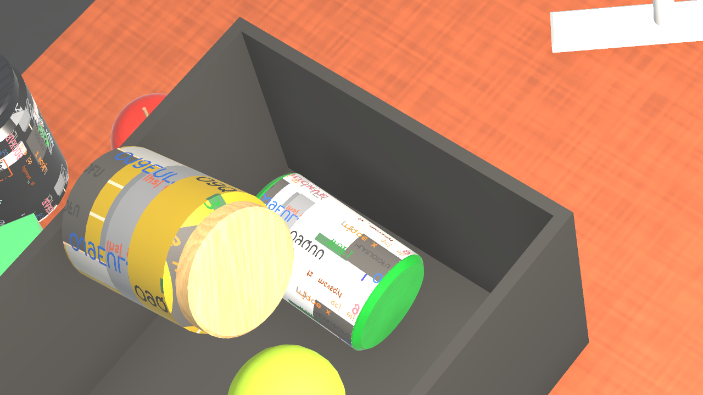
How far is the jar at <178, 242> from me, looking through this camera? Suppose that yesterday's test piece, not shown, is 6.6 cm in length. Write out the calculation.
Physical span ≈ 14.3 cm
Opposite edges: (69, 195), (285, 291)
Span in the image = √((285 - 69)² + (291 - 195)²) = 236 px
Focal length ≈ 2030 px
Depth = focal length × physical span / span in the image = 2030 × 14.3 / 236 = 123.0 cm
